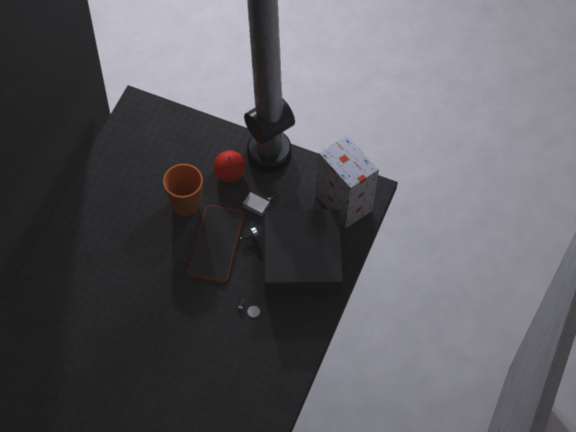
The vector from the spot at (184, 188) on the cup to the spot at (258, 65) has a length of 1.1 ft.
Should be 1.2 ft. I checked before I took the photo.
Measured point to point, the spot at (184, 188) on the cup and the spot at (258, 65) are 1.2 ft apart.
